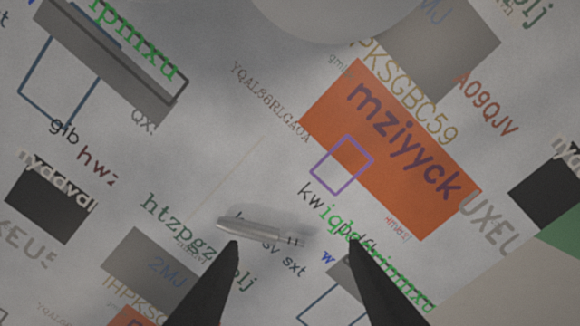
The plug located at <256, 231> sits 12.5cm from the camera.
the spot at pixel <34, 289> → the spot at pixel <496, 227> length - 30.7cm
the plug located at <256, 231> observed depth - 12.5cm
